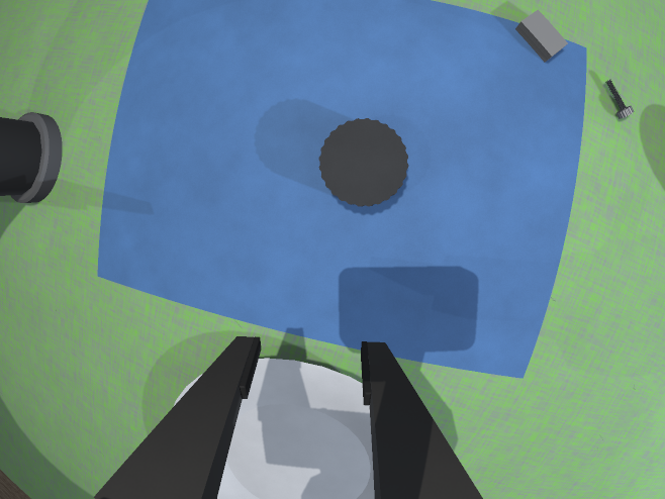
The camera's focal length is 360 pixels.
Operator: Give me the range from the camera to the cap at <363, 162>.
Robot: approx. 20.5 cm
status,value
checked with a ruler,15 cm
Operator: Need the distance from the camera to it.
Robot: 15 cm
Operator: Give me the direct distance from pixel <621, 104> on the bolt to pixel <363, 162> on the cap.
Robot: approx. 14.9 cm
